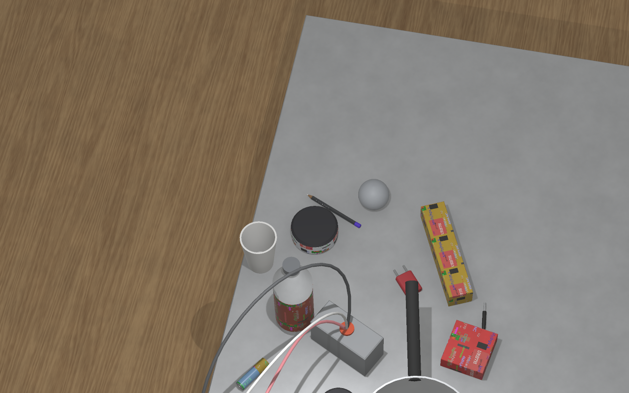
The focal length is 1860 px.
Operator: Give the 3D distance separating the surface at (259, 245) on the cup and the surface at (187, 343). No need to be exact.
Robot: 0.8 m
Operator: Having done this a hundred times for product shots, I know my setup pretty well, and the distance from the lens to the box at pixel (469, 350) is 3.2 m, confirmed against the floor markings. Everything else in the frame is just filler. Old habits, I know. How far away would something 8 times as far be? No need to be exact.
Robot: 25.6 m
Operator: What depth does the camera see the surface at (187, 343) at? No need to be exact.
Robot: 4.1 m
